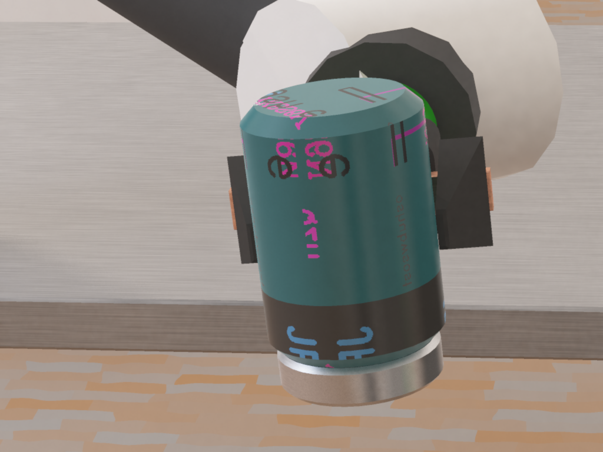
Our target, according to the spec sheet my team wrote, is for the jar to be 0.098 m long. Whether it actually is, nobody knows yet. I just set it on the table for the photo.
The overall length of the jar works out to 0.12 m.
